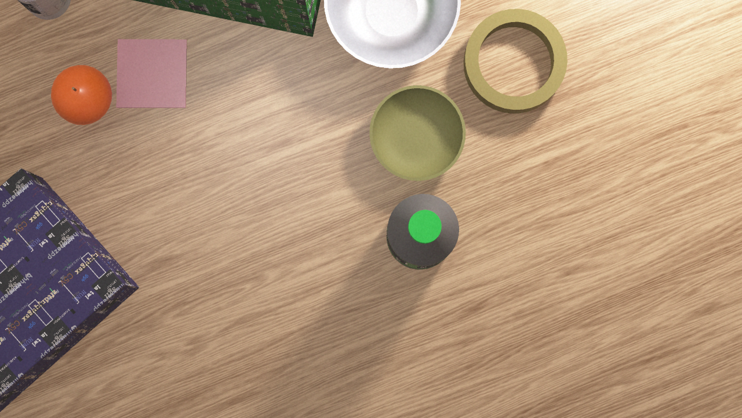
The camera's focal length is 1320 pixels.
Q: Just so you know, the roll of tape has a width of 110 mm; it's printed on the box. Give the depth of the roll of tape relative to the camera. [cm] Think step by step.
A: Physical span = 11.0 cm (given)
Edge pixels: (467, 45), (563, 77)
Apparent span = √((563 - 467)² + (77 - 45)²) = 101 px
Distance = focal length × physical span / apparent span = 1320 × 11.0 / 101 = 143.8 cm
